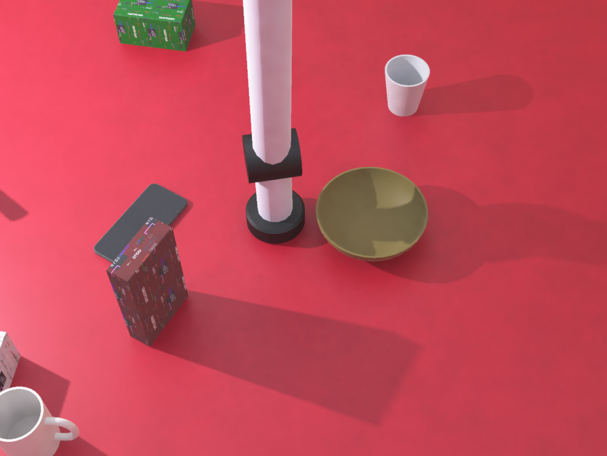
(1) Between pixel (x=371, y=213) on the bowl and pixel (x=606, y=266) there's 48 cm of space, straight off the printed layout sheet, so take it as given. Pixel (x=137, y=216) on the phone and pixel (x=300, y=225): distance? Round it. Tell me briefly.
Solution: As the crow flies, pixel (x=137, y=216) on the phone to pixel (x=300, y=225) is 34 cm.
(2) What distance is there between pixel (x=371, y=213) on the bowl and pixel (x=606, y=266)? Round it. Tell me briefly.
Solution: Taking depth into account, pixel (x=371, y=213) on the bowl and pixel (x=606, y=266) are 48 cm apart.
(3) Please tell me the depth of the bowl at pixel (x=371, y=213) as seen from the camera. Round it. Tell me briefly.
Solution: In camera coordinates, the bowl at pixel (x=371, y=213) has a depth of 181 cm.
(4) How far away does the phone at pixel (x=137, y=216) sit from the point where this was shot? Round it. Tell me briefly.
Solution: The z-distance from the camera to the phone at pixel (x=137, y=216) is 180 cm.
